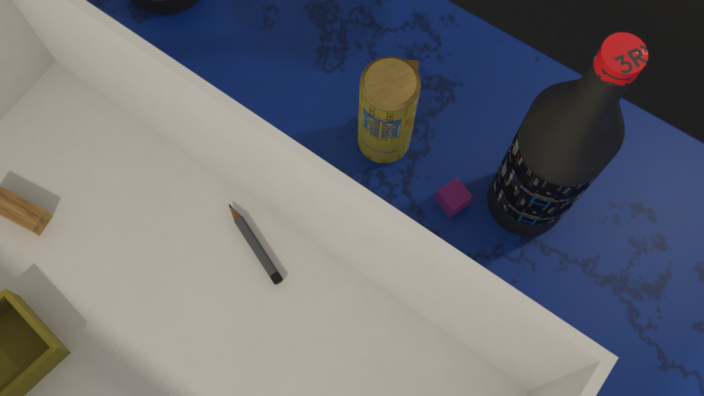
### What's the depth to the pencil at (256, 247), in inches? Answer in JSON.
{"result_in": 30.3}

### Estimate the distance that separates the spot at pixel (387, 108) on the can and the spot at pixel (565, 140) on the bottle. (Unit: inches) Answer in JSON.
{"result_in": 6.4}

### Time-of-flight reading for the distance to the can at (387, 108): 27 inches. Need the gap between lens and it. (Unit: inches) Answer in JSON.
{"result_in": 27}

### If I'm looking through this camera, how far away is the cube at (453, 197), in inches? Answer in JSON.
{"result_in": 30.5}

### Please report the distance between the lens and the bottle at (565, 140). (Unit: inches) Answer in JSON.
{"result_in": 23.4}

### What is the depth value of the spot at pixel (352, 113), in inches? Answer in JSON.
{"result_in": 32.6}

